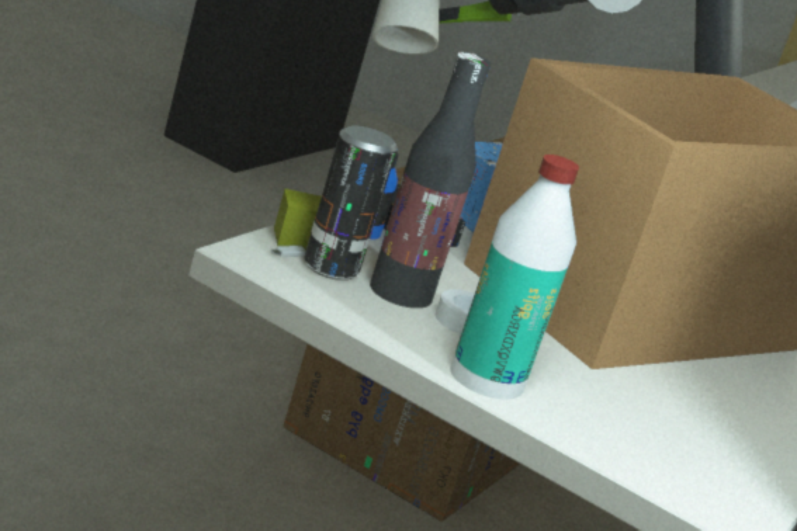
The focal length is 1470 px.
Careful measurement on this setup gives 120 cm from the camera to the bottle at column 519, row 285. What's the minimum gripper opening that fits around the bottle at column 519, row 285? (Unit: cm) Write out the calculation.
Depth = 120.0 cm (given)
Opposite edges: (485, 263), (560, 288)
Apparent size = √((560 - 485)² + (288 - 263)²) = 79 px
Actual size = depth × apparent size / focal length = 120.0 × 79 / 1470 = 6.4 cm
